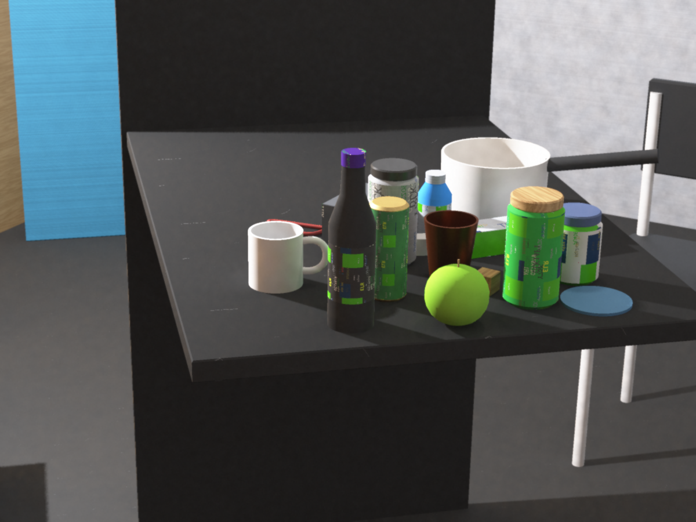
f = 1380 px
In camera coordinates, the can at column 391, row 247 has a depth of 6 feet.
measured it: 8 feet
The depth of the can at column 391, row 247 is 8 feet.
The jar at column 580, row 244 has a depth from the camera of 8 feet.
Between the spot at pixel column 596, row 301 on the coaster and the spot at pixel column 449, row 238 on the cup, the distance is 1 foot.
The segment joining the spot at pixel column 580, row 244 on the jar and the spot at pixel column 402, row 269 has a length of 1 foot.
